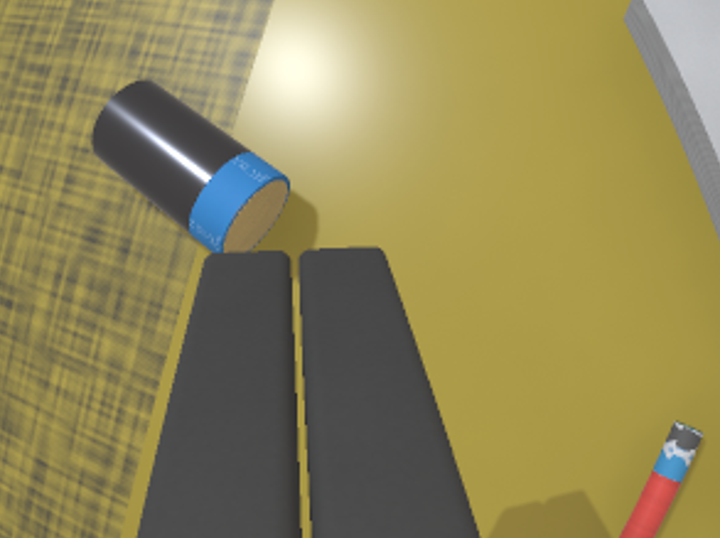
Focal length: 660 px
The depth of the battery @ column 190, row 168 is 19 centimetres.
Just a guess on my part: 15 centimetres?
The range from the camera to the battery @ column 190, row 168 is 19 centimetres.
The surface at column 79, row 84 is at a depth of 24 centimetres.
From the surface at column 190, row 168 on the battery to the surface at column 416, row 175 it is 7 centimetres.
